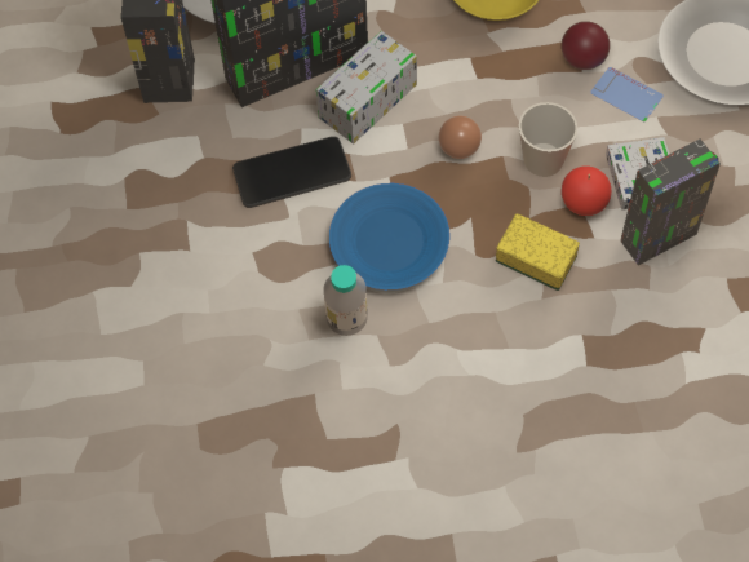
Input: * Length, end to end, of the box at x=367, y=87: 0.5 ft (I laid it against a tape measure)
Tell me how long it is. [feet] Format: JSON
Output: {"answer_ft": 0.5}
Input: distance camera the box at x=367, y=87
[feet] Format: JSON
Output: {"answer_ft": 6.5}
